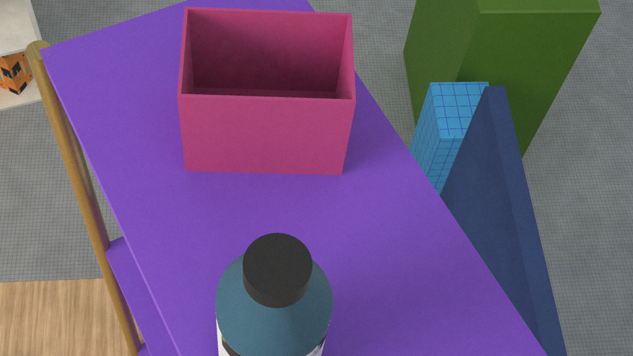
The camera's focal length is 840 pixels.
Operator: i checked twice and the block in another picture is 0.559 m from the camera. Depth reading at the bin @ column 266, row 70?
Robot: 0.544 m
